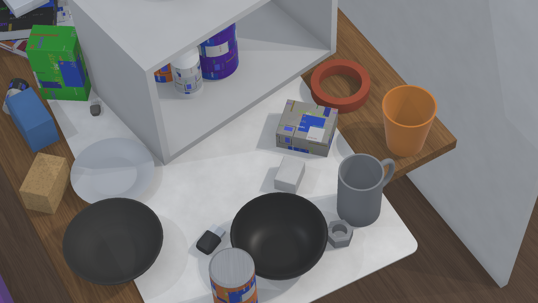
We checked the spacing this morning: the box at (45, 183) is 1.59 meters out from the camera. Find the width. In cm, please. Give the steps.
Depth ≈ 159.0 cm (your figure)
Endpoints: (27, 174), (64, 191)
Span in pixels = √((64 - 27)² + (191 - 174)²) = 41 px
Focal length ≈ 970 px
Physical span = depth · span in pixels / focal length = 159.0 · 41 / 970 = 6.7 cm
